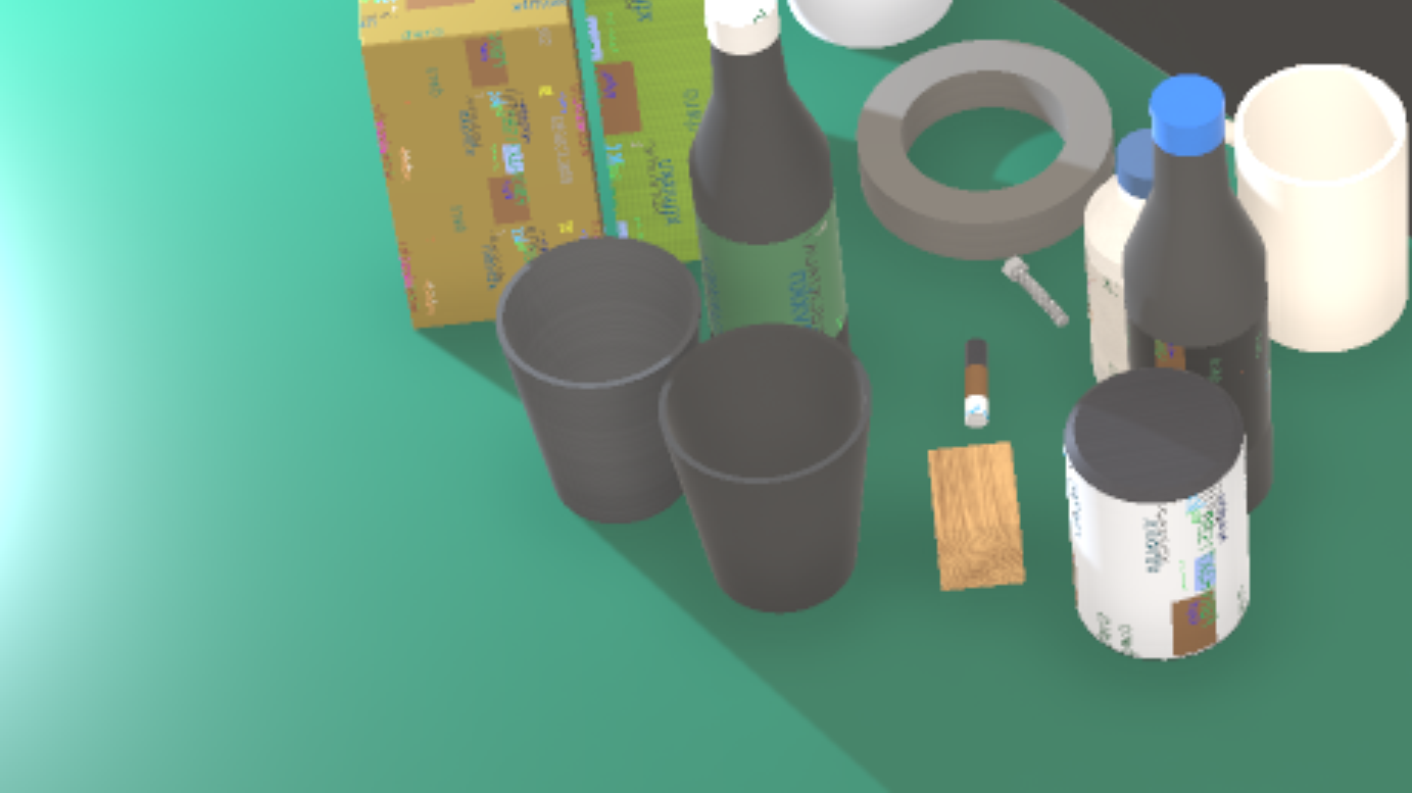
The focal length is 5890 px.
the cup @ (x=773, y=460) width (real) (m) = 0.08
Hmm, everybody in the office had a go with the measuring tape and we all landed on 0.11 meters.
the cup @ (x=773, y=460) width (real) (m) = 0.11
